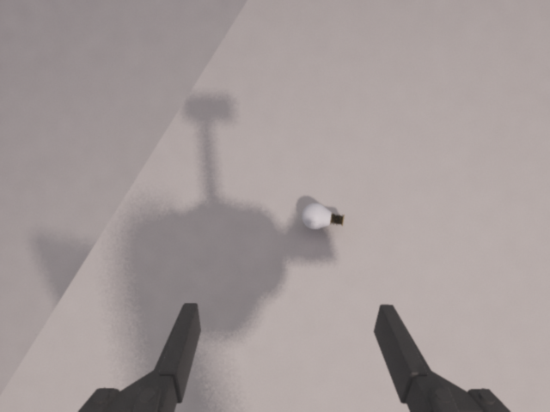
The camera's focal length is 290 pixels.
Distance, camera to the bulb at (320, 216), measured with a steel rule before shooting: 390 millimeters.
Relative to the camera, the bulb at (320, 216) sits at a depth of 390 millimeters.
